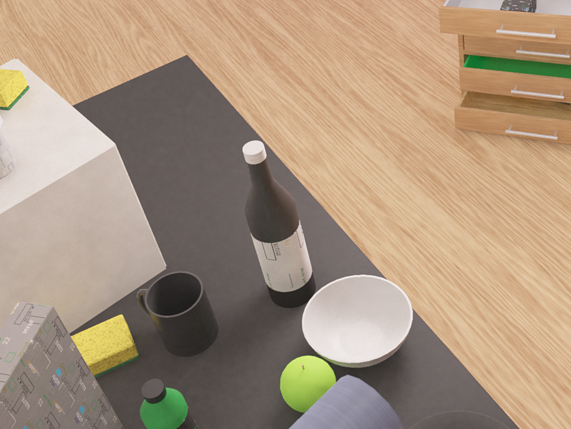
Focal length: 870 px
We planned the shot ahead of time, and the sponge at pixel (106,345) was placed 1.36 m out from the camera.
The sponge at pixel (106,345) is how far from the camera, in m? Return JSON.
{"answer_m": 1.36}
